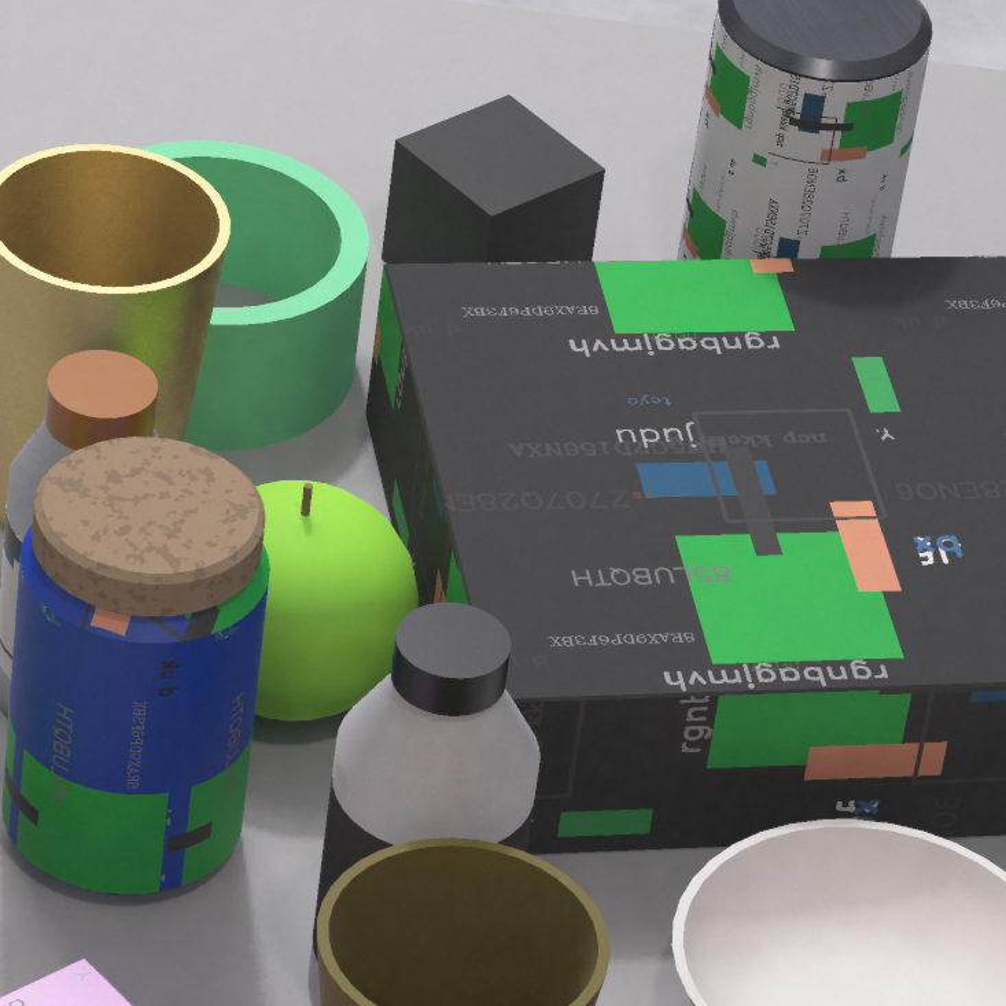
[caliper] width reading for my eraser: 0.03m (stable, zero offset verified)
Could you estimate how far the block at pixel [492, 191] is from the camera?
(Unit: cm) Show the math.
Real size ≈ 6.6 cm
Opposite edges: (391, 179), (603, 179)
Size in the image = 603 - 391 = 212 px
Focal length ≈ 5730 px
Distance = focal length · real size / size in the image = 5730 · 6.6 / 212 = 178.4 cm
